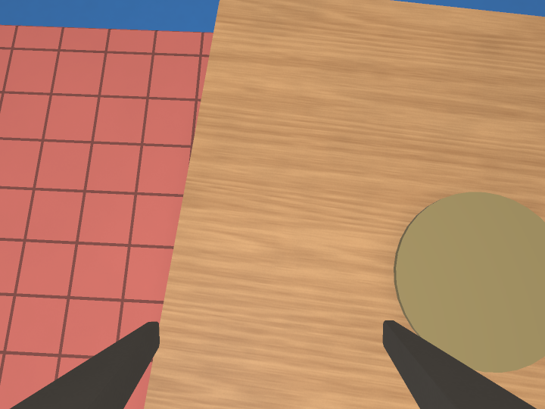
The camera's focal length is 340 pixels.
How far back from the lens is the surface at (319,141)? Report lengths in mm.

~216 millimeters

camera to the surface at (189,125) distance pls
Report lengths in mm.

~222 millimeters

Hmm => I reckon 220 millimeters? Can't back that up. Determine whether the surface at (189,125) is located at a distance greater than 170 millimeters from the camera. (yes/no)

yes

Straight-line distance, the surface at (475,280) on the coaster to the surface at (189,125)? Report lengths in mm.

~195 millimeters

